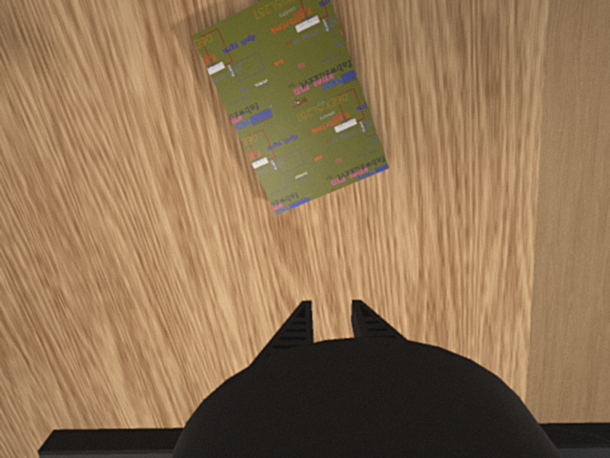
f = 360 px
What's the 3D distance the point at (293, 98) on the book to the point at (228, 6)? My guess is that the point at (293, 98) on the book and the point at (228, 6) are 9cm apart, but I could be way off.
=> approximately 10cm
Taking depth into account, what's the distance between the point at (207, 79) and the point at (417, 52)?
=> approximately 20cm
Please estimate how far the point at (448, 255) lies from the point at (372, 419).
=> approximately 39cm
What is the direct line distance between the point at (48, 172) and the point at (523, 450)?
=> approximately 45cm
